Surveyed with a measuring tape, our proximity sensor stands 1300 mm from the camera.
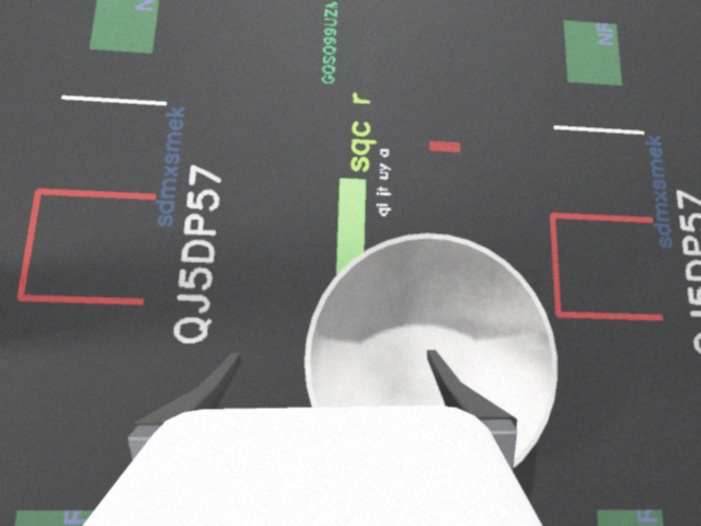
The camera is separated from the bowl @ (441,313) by 239 mm.
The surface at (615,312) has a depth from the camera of 250 mm.
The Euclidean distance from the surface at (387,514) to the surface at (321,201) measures 209 mm.
